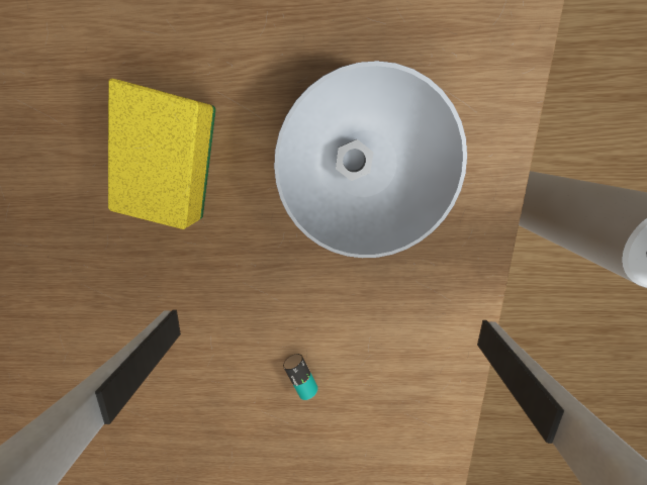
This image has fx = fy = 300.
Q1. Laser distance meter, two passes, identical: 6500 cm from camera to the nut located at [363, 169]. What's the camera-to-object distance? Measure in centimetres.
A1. Roughly 27.2 cm. The 6500 cm figure must have the wrong number or unit.

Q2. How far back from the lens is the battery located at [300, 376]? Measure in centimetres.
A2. 35.3 cm.

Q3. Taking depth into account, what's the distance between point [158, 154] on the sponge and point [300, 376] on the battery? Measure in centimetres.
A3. 28 cm.

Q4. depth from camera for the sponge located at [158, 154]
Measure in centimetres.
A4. 25.6 cm.

